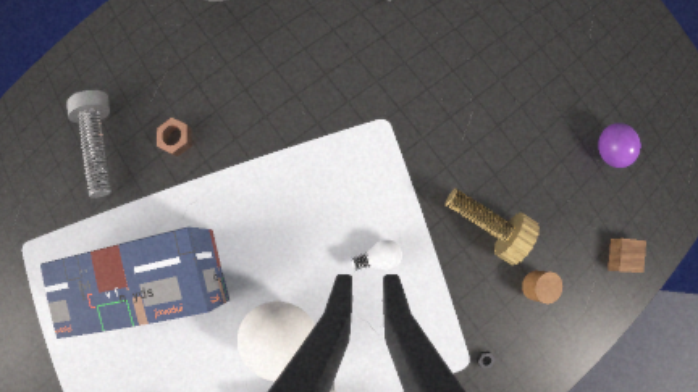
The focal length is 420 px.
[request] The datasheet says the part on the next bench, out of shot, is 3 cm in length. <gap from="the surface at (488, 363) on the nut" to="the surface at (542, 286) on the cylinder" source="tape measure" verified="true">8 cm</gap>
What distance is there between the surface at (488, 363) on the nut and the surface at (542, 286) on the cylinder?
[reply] 8 cm.
